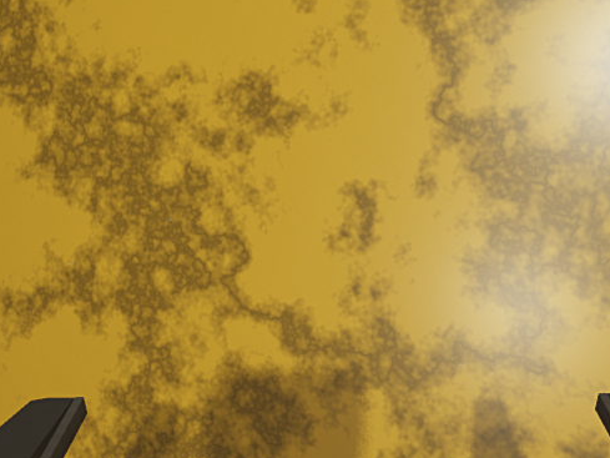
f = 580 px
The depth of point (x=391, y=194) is 0.23 m.
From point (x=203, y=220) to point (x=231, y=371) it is 0.07 m.
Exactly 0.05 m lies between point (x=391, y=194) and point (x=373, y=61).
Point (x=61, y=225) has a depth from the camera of 0.26 m.
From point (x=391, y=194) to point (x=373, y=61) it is 0.05 m.
